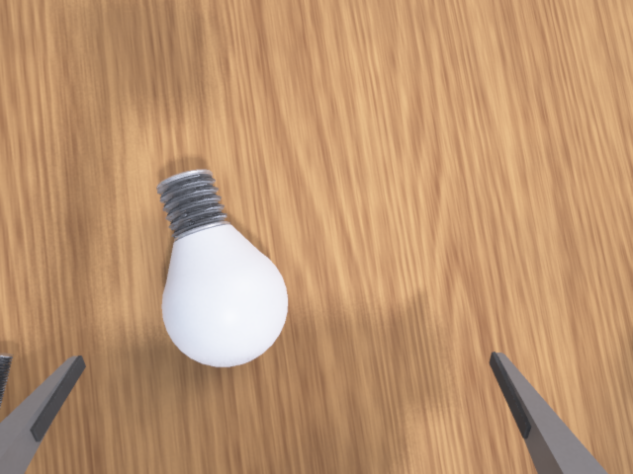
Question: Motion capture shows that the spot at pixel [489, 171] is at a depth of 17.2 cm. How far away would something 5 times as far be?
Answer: 86 cm

